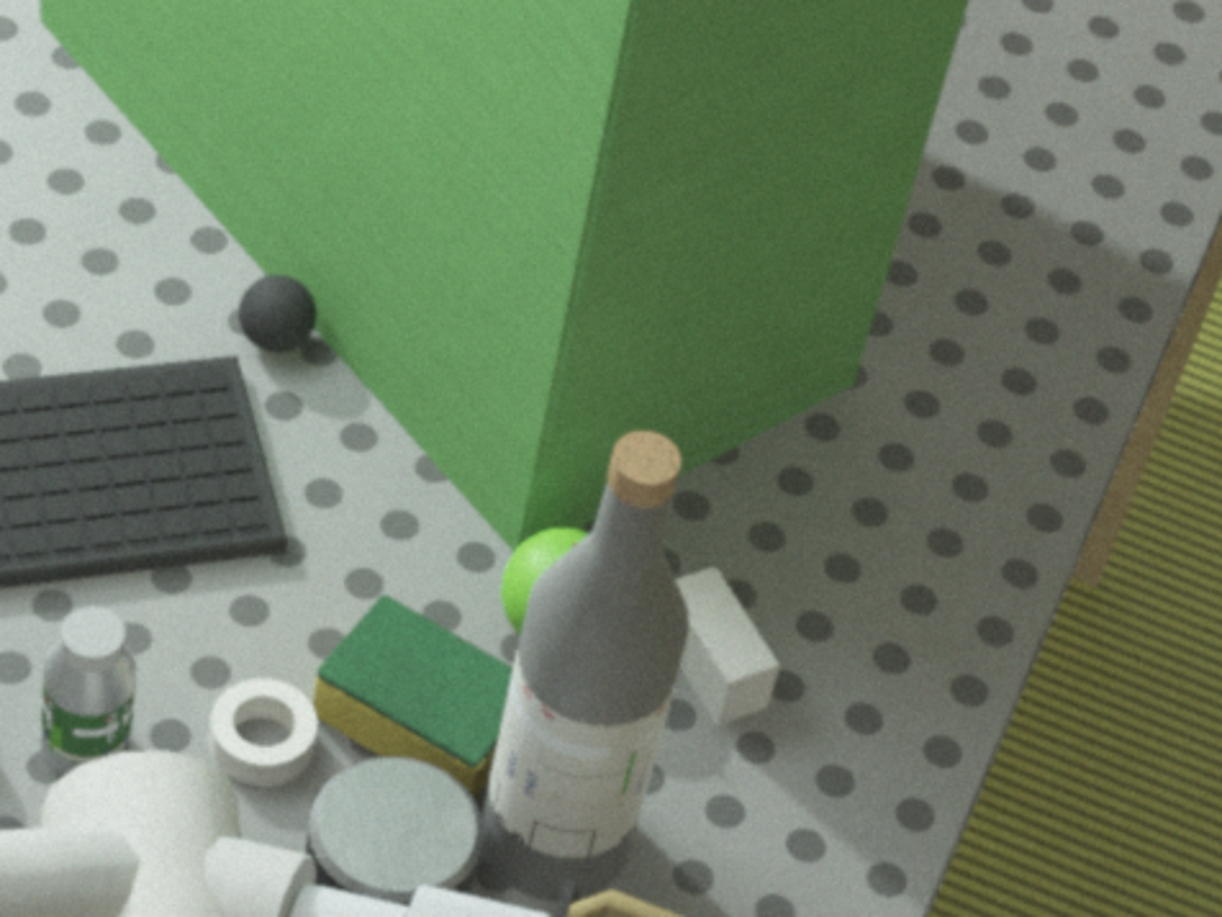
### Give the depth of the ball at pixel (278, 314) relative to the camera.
6.5 ft

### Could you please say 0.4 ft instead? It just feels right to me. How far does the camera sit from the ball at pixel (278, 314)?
6.5 ft

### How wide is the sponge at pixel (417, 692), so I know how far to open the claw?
0.3 ft

